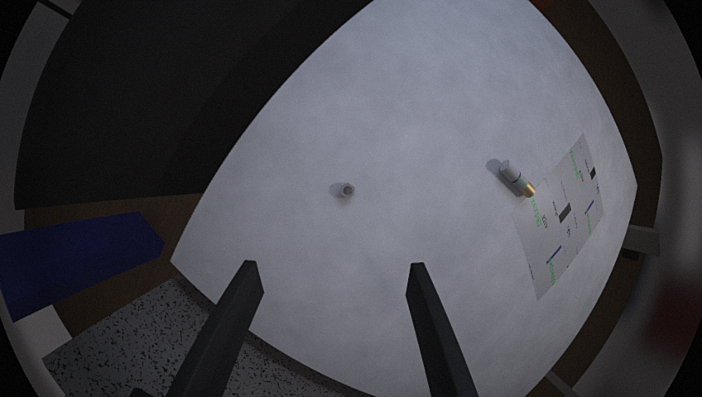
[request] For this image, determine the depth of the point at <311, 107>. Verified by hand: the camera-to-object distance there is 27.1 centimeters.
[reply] 27.1 centimeters
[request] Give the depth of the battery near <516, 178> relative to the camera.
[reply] About 26.9 centimeters
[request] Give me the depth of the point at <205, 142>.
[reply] About 45 centimeters
